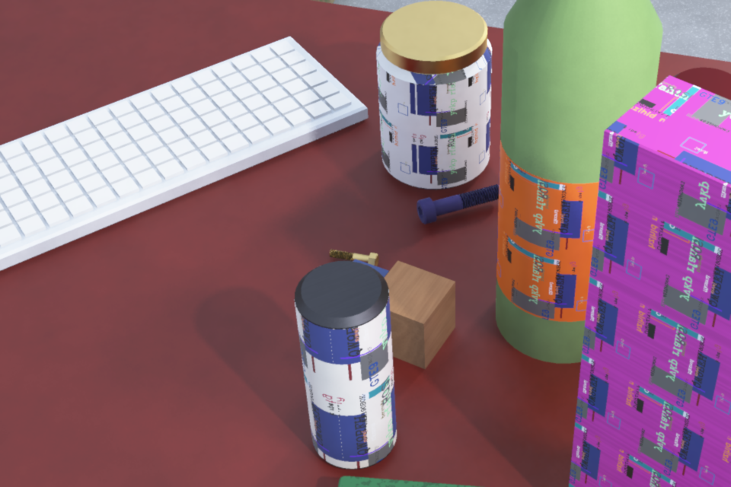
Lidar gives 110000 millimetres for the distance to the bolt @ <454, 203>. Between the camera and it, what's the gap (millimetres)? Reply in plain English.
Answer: I think there's been a mix-up: it looks like 923 millimetres, not 110000 millimetres.
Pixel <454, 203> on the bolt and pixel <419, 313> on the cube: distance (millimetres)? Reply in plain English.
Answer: Roughly 147 millimetres in a straight line.
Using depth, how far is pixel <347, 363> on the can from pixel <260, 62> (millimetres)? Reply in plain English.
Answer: They're about 441 millimetres apart.
